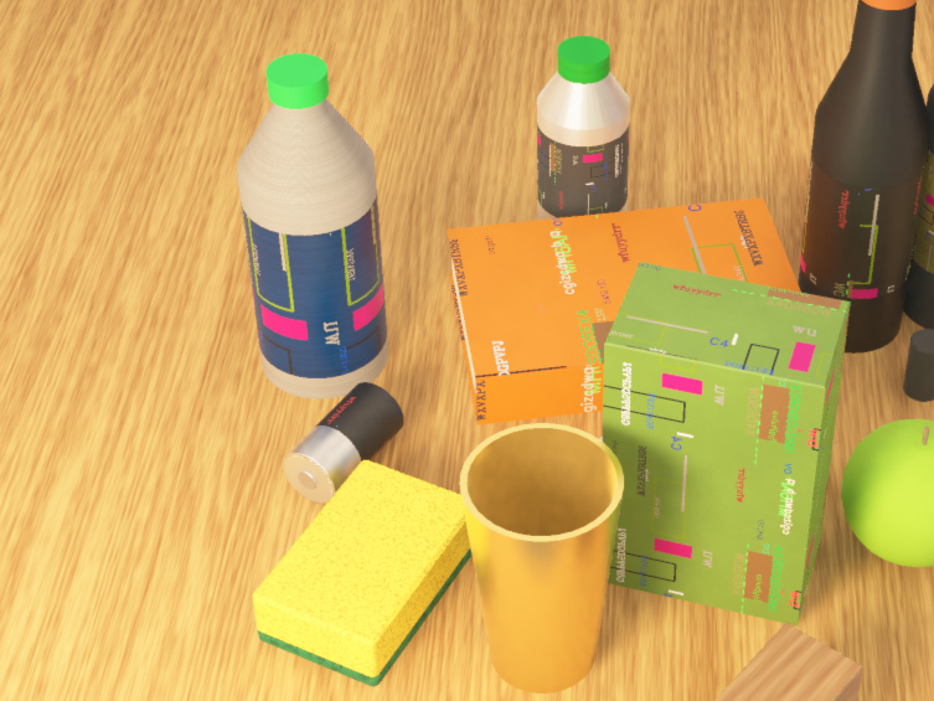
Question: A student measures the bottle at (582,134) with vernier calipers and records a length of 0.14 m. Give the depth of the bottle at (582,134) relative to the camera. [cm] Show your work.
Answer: Actual size = 14.0 cm, as given
Edges: (583, 36), (583, 215)
Apparent size = 215 − 36 = 179 px
Focal length ≈ 1960 px
Depth = focal length × actual size / apparent size = 1960 × 14.0 / 179 = 153.3 cm
